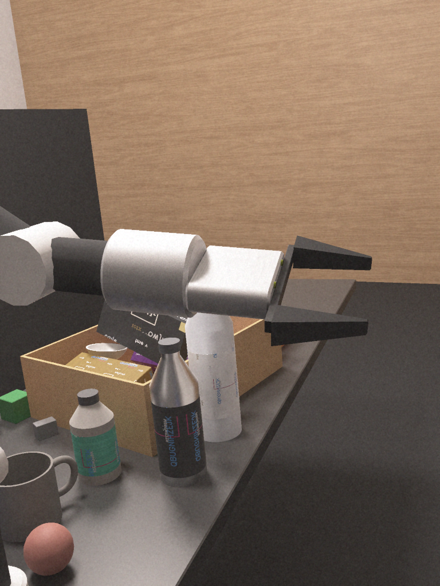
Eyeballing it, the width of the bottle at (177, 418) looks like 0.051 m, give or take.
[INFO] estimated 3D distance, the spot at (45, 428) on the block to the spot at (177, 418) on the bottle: 0.315 m.
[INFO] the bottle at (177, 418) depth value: 0.832 m.
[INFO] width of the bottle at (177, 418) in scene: 0.066 m.
